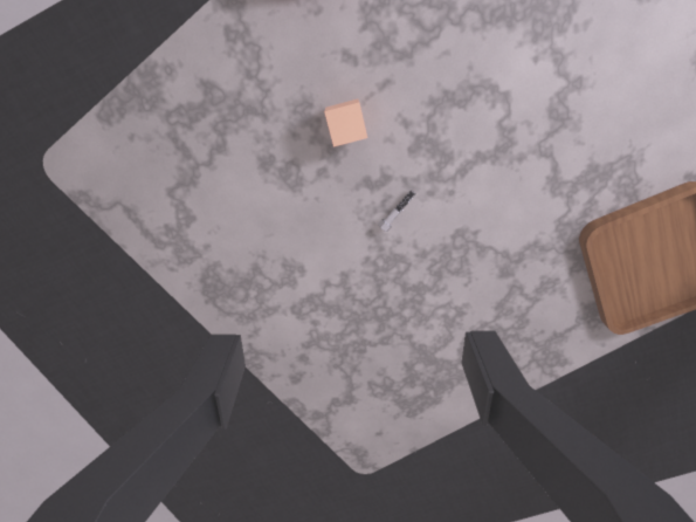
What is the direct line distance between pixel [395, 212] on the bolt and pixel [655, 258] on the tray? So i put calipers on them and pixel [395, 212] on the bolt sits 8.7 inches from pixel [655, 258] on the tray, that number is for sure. 8.7 inches
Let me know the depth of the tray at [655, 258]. approximately 14.3 inches
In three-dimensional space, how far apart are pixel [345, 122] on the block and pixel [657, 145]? approximately 9.2 inches
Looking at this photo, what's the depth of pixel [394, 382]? approximately 16.6 inches
